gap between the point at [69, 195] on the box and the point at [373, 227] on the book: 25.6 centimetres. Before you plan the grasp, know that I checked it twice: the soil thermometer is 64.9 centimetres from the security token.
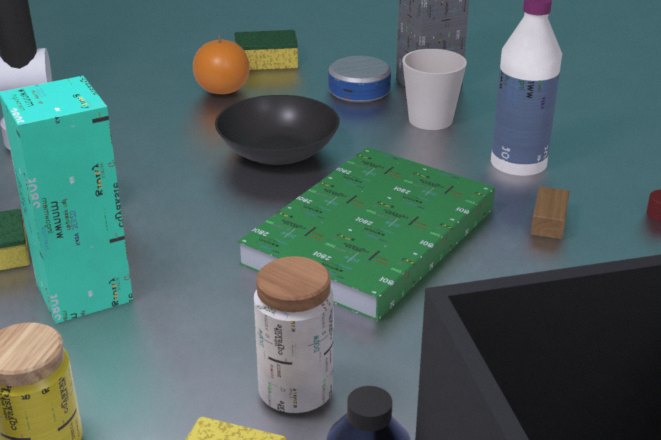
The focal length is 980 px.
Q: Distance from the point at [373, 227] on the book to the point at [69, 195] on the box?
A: 25.6 centimetres.
